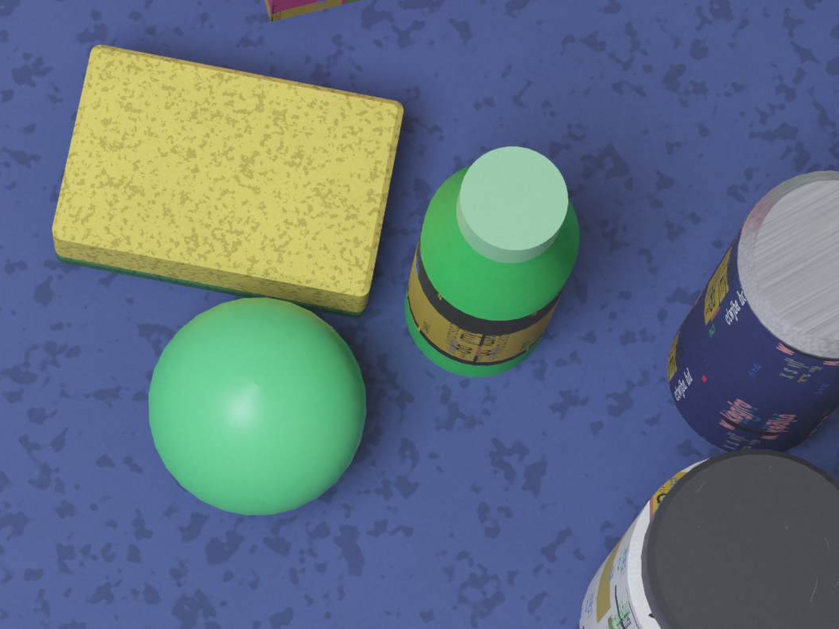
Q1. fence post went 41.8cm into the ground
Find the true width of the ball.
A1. 6.4cm

